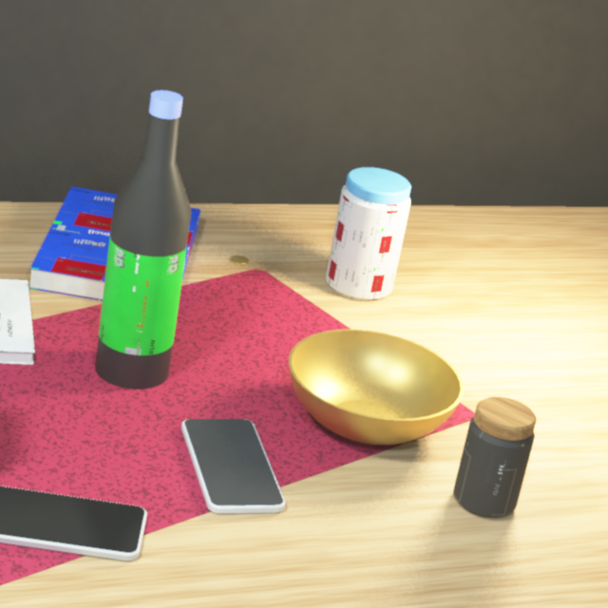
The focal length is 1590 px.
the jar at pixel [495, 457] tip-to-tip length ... 11 cm.
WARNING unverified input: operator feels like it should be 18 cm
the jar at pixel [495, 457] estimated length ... 11 cm.
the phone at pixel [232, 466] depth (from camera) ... 149 cm.
